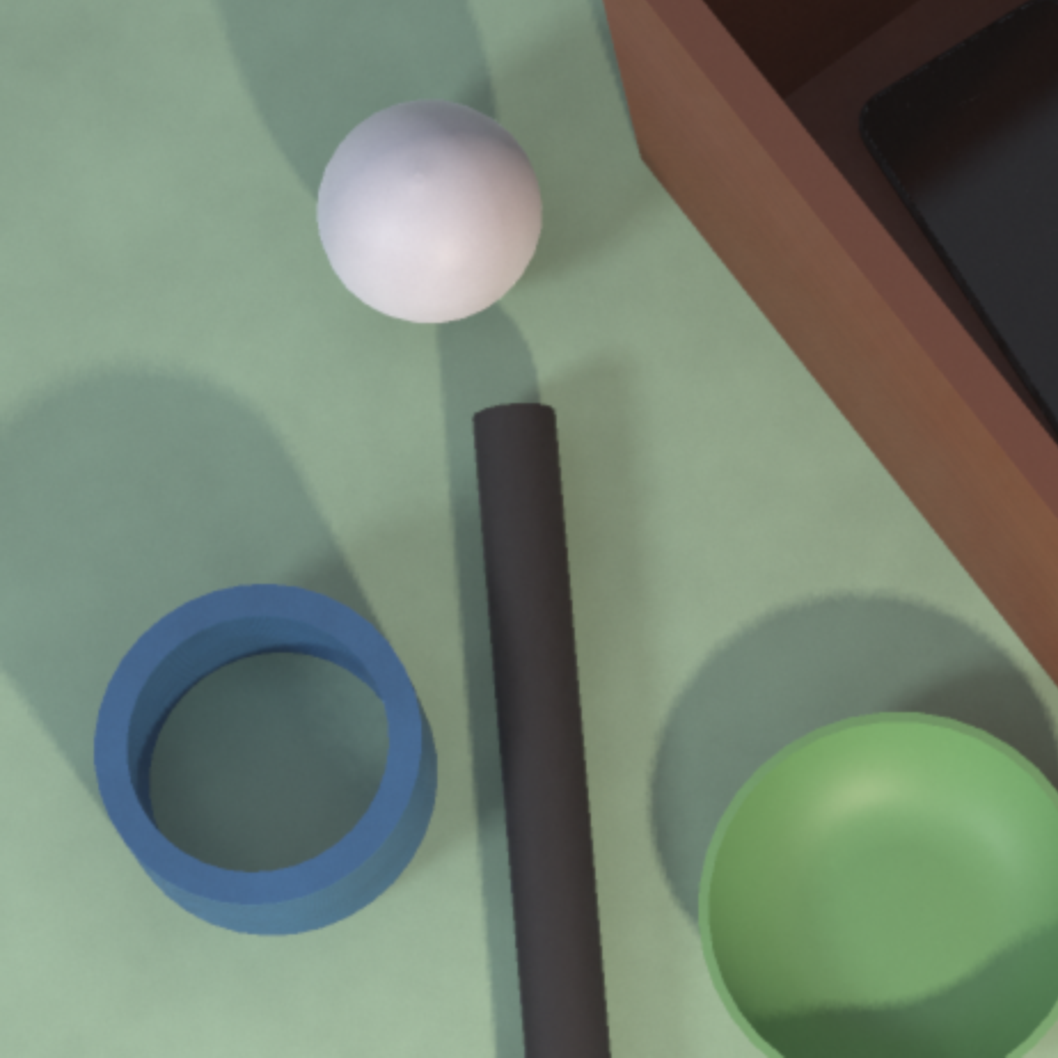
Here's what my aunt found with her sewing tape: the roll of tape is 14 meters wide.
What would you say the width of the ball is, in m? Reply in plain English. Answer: That'd be about 0.06 meters.
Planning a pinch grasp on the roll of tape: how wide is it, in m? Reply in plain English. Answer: About 0.09 meters, going by the photo. Is 14 meters a typo?
